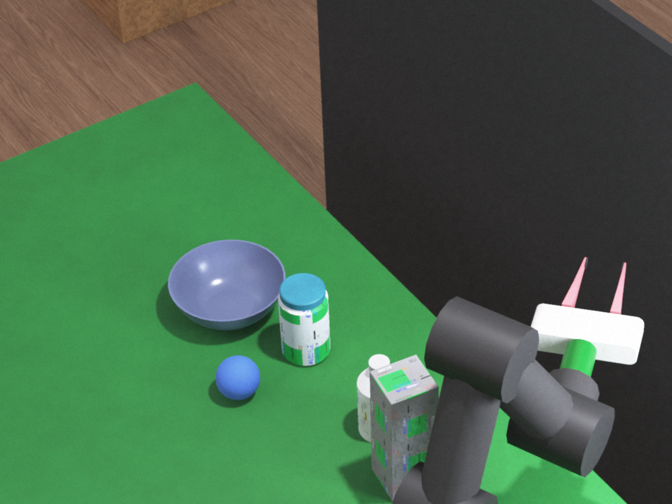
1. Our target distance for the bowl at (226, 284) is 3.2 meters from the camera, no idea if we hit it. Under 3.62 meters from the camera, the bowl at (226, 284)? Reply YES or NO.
YES
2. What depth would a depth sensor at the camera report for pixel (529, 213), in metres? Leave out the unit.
2.71
